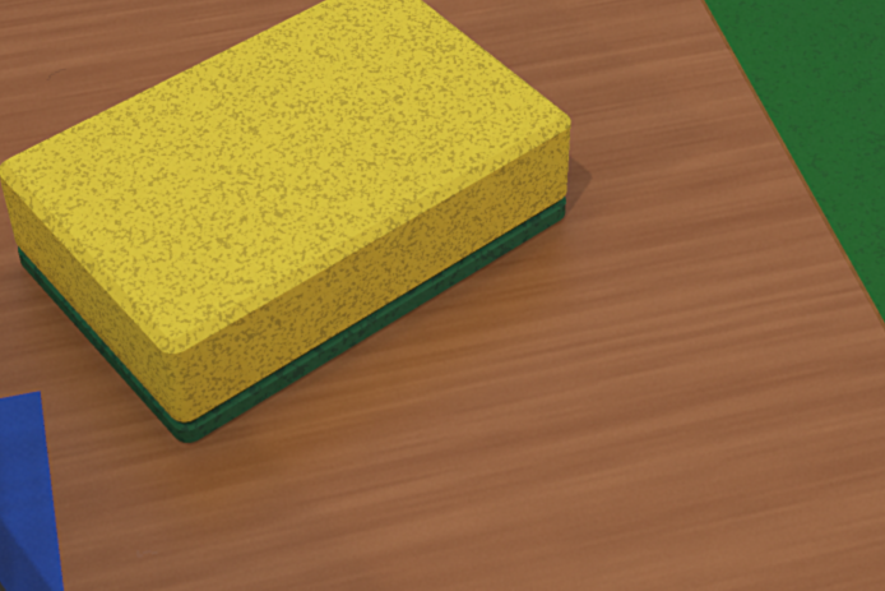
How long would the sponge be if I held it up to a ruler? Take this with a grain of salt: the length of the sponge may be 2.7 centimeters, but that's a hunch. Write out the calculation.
Depth ≈ 40.4 cm
Opposite edges: (71, 319), (497, 60)
Span in the image = √((497 − 71)² + (319 − 60)²) = 499 px
Focal length ≈ 1850 px
Physical span = depth × span in the image / focal length = 40.4 × 499 / 1850 = 10.9 cm
